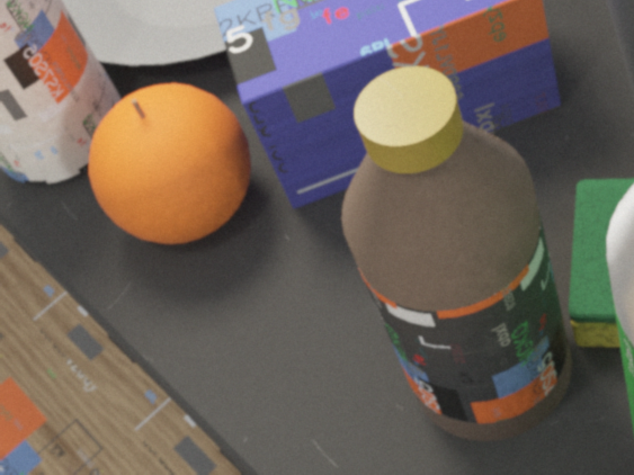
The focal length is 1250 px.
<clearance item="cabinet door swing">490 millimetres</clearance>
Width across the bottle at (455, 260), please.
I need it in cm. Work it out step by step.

Depth: about 40.1 cm
Endpoints: (368, 290), (540, 216)
Size in the image = sqrt((540 - 368)^2 + (290 - 216)^2) = 187 px
Physical size = depth * size in the image / focal length = 40.1 * 187 / 1250 = 6.0 cm
